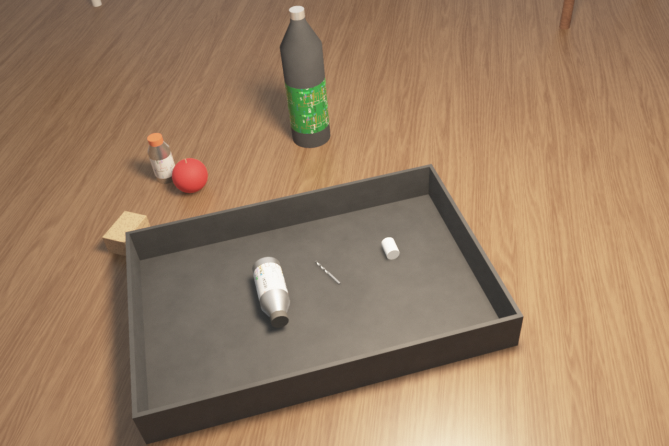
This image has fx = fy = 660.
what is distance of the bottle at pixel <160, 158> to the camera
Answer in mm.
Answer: 1398mm
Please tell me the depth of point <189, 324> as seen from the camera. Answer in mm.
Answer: 1152mm
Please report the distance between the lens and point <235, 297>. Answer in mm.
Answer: 1190mm
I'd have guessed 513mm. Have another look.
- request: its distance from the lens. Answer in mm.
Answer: 1190mm
